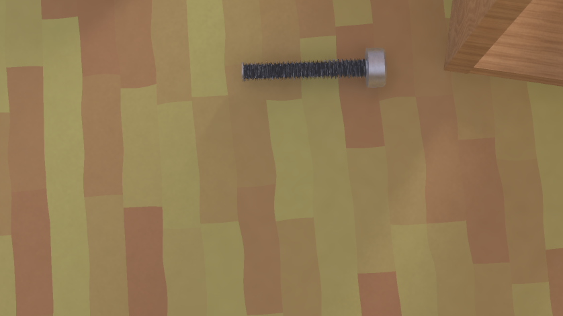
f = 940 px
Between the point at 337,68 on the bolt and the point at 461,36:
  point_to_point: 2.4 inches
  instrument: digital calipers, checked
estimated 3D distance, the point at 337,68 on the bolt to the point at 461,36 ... 2.4 inches.
